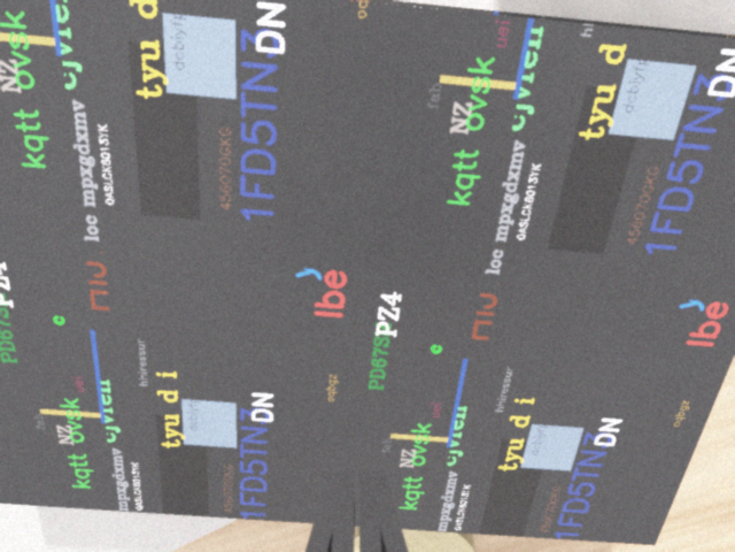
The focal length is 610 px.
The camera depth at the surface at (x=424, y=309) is 14.1 cm.
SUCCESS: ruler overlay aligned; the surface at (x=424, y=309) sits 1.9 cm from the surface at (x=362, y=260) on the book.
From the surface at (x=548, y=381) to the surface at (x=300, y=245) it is 6.9 cm.
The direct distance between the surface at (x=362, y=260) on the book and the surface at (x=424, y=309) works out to 1.9 cm.
